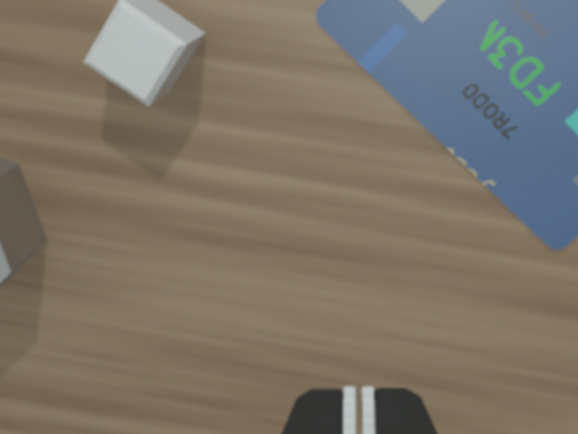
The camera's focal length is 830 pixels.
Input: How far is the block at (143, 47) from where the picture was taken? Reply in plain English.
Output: Maybe 19 cm.
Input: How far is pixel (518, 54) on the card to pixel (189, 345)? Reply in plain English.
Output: Around 12 cm, point to point.
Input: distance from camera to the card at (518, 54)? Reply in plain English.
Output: 19.2 cm, roughly.
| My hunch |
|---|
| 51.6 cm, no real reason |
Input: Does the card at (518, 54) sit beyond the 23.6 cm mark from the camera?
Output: No.
